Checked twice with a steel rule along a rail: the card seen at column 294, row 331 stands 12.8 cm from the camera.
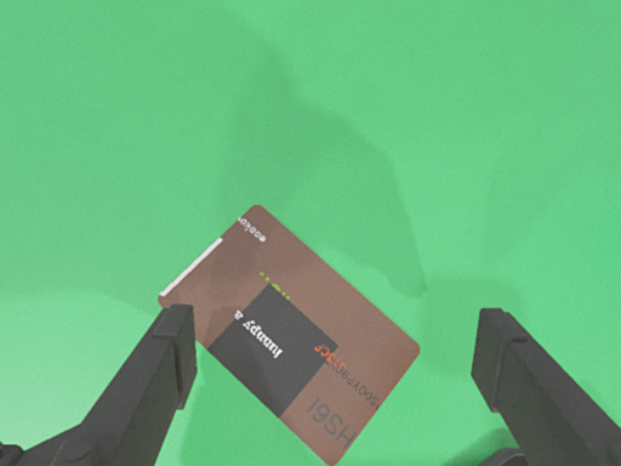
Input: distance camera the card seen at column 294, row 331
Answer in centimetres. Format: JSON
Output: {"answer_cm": 12.8}
